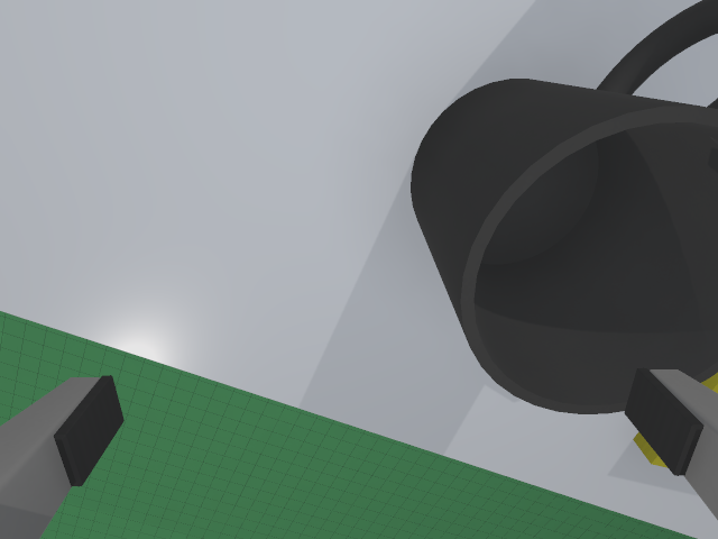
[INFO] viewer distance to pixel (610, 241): 16.2 centimetres
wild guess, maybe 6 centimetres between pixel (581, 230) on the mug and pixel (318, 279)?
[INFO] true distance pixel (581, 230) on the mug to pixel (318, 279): 10.9 centimetres
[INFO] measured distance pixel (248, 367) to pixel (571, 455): 18 centimetres
